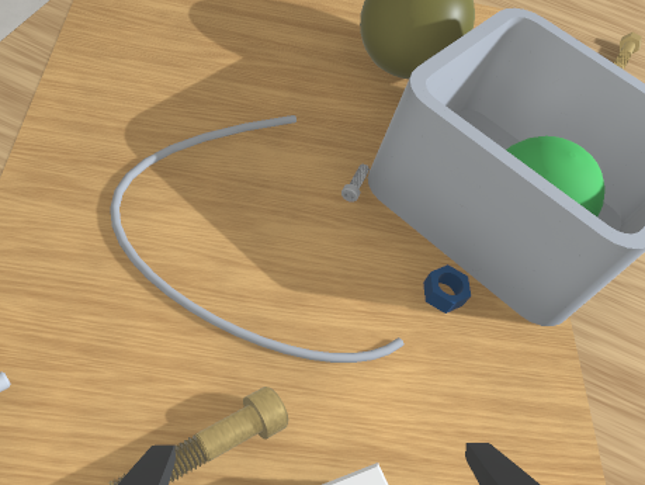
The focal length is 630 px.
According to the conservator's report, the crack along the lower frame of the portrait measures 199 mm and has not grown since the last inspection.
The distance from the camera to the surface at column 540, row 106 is 368 mm.
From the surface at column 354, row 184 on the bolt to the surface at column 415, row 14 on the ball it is 101 mm.
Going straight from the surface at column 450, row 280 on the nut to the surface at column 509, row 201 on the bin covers 51 mm.
